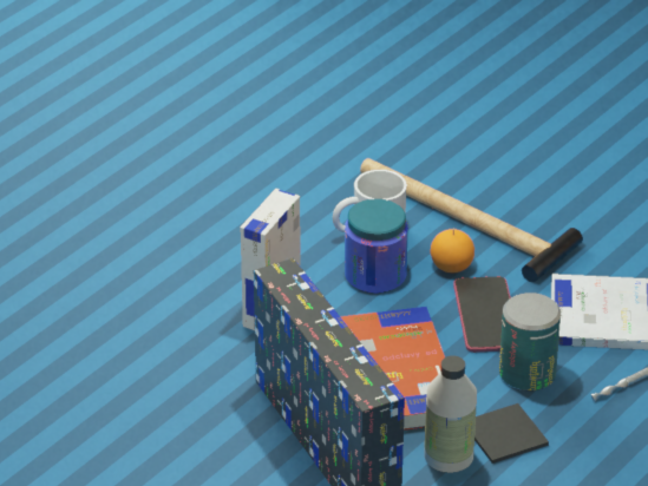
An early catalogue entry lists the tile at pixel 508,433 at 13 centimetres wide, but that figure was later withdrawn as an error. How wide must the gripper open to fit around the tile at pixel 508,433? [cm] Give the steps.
Depth ~ 297.3 cm
Opposite edges: (475, 443), (534, 423)
Apparent size = sqrt((534 - 475)**2 + (443 - 423)**2) = 62 px
Focal length ~ 2350 px
True size = depth * apparent size / focal length = 297.3 * 62 / 2350 = 7.8 cm
